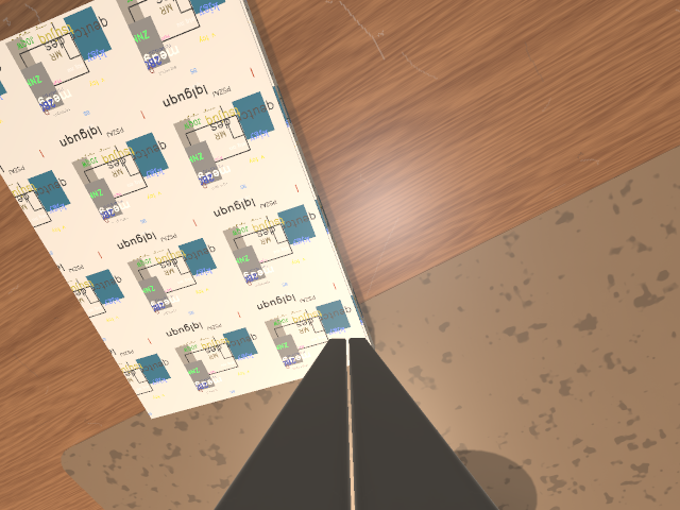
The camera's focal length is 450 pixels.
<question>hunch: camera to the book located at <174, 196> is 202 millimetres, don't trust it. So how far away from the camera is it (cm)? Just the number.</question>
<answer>22.5</answer>
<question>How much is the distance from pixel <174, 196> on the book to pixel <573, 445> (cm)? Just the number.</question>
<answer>28.3</answer>
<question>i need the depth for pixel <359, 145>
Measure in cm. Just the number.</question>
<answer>22.4</answer>
